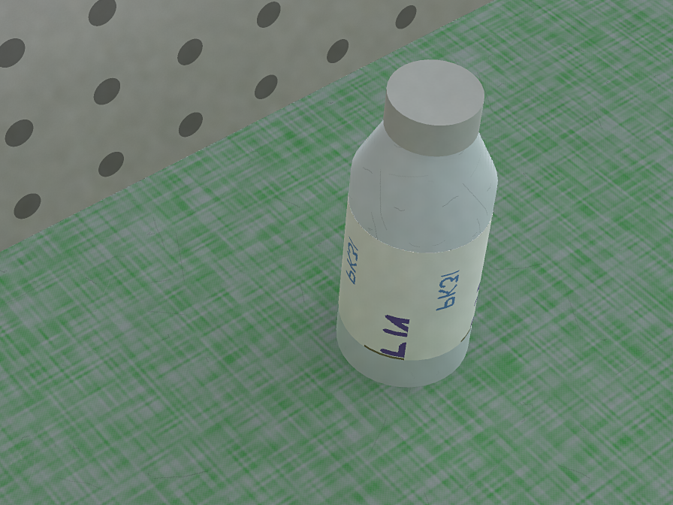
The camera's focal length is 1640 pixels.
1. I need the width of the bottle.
1.8 inches
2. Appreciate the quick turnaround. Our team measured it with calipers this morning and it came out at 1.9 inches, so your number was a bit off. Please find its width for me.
1.9 inches
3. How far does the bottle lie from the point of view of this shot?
21.1 inches
